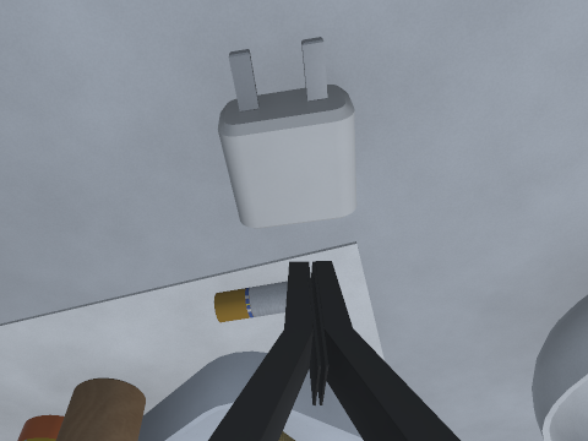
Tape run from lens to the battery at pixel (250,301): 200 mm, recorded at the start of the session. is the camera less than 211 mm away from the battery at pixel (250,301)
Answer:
yes
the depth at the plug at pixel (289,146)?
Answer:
136 mm
